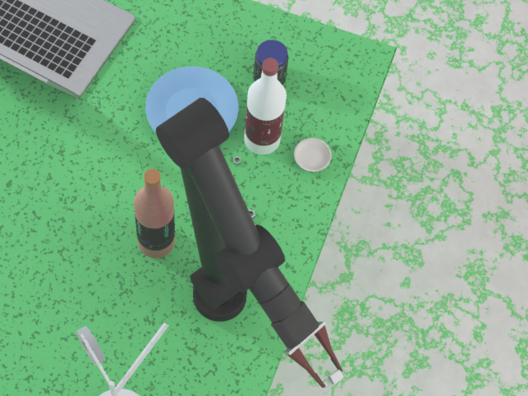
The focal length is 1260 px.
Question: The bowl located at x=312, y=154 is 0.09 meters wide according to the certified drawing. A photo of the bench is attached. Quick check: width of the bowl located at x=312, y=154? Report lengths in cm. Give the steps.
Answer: Real size = 9.0 cm, as given
There's nothing to calculate: the width is 9.0 cm.
